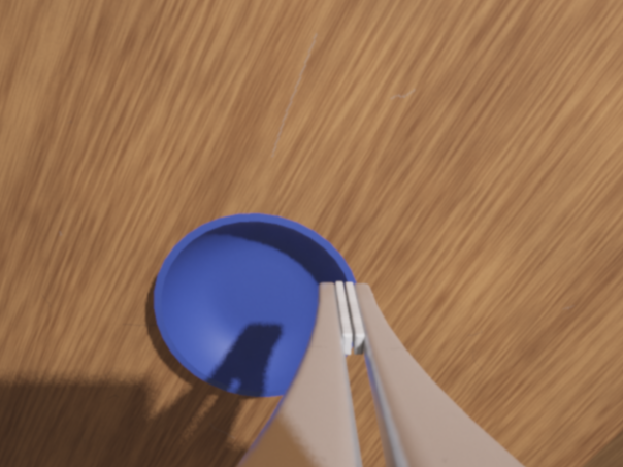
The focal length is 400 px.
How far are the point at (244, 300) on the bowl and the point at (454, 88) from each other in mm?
123 mm
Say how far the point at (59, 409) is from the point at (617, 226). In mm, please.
280 mm
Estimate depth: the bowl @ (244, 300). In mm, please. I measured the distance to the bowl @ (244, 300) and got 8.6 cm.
86 mm
